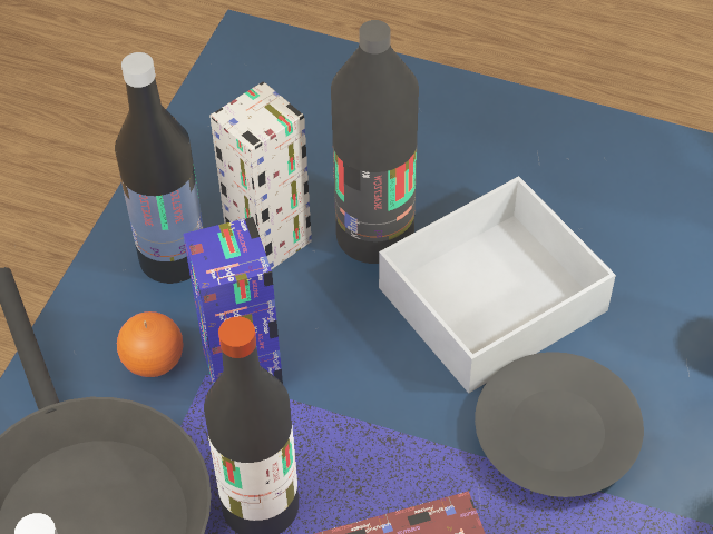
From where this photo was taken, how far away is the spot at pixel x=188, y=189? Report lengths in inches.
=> 58.8
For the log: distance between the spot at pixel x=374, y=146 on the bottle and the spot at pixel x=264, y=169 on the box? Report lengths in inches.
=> 4.6
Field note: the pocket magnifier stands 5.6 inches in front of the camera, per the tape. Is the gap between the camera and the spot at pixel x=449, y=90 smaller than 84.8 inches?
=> Yes.
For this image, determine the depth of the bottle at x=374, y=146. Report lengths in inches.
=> 57
